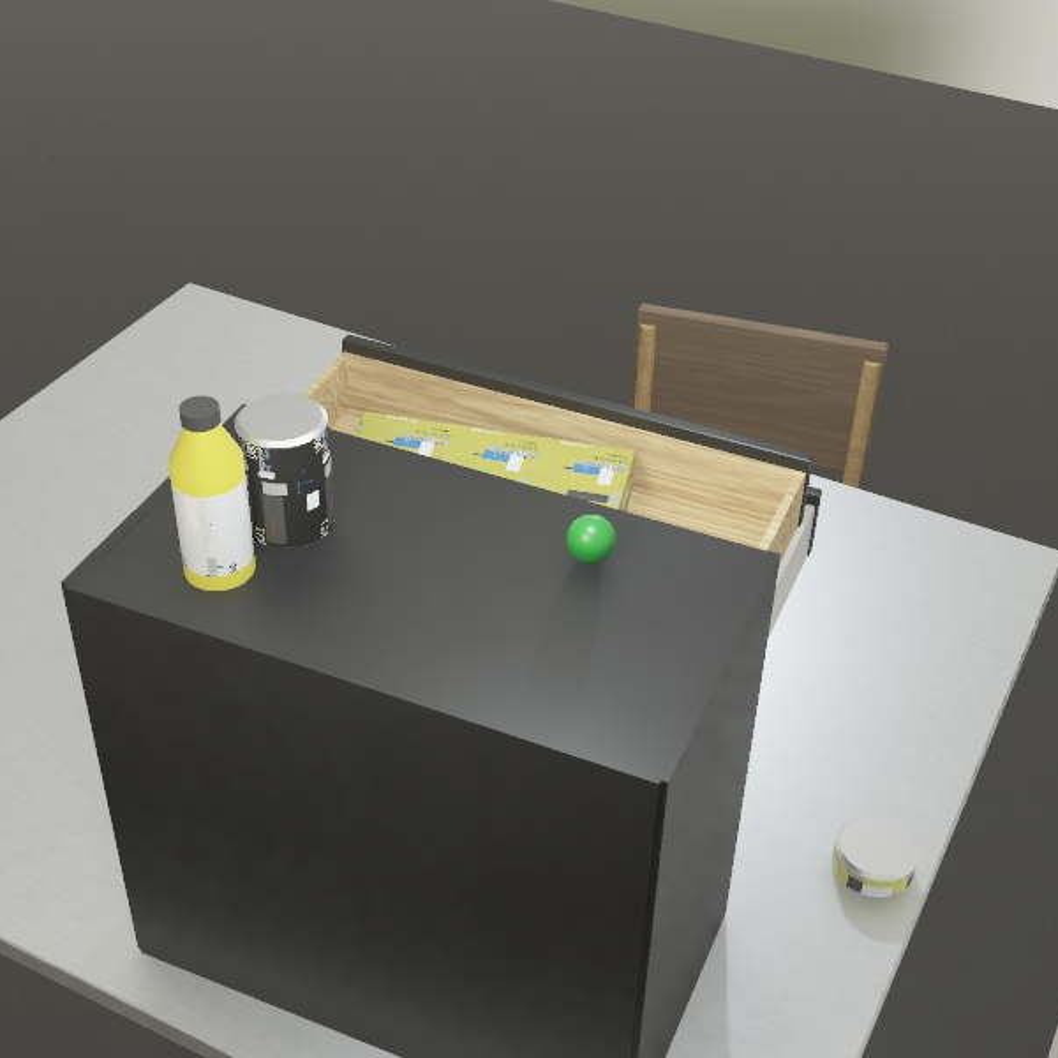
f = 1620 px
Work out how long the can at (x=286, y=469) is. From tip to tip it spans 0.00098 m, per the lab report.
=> 0.00098 m can't be right. It looks like about 0.12 m.
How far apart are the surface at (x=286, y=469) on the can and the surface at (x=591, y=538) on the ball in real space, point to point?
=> I'd say 0.25 m.
